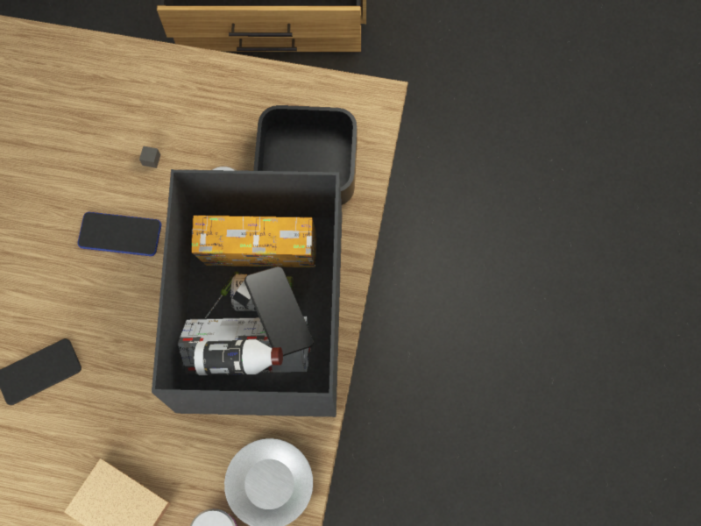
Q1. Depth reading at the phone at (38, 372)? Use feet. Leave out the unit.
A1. 6.1

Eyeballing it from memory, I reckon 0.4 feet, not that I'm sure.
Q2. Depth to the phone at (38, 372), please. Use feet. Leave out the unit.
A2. 6.1

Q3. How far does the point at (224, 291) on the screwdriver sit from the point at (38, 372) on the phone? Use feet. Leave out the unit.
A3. 1.2

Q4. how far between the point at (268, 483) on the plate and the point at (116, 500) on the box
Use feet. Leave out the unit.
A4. 0.9

